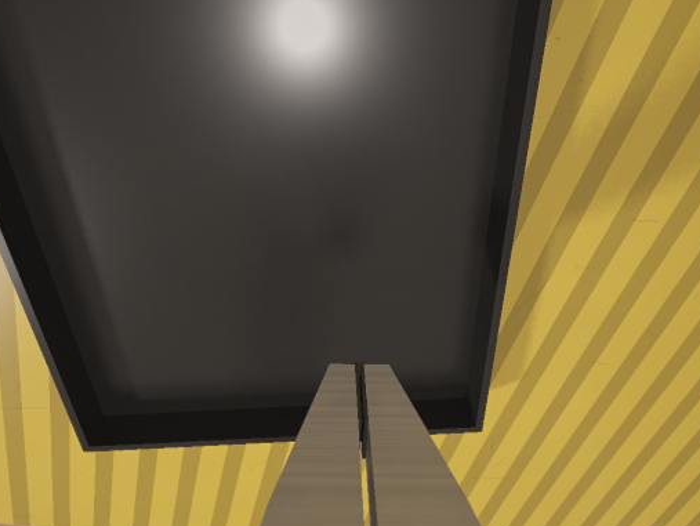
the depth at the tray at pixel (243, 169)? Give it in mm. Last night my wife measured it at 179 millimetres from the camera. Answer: 179 millimetres
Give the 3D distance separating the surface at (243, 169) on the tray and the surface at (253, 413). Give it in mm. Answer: 114 millimetres
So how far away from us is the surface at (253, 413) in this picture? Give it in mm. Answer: 231 millimetres
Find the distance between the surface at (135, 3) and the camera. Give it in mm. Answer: 153 millimetres
